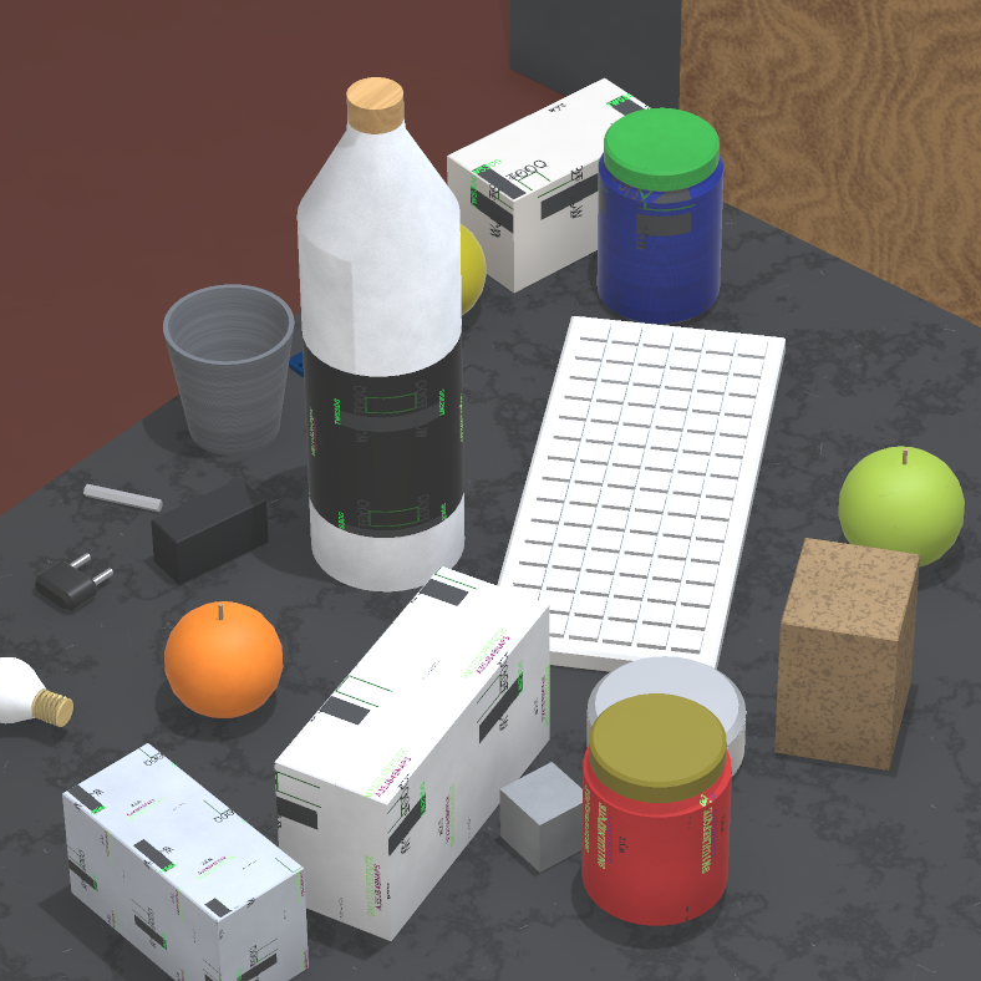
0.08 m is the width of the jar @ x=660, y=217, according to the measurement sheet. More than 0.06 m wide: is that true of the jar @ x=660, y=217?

yes

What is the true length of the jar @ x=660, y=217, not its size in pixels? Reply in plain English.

0.14 m end to end.

